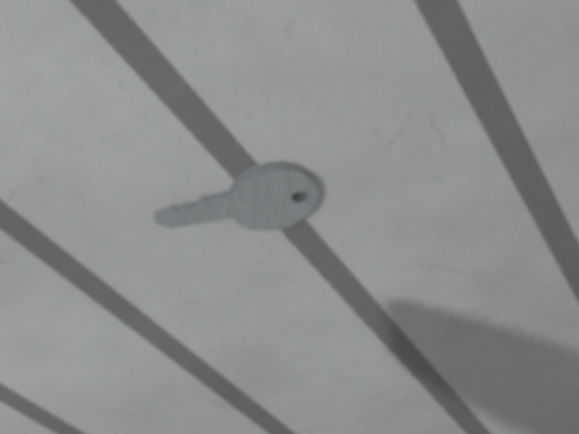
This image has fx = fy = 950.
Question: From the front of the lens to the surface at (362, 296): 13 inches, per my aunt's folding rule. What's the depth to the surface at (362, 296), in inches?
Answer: 13

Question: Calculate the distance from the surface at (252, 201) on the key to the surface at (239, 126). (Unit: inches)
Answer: 1

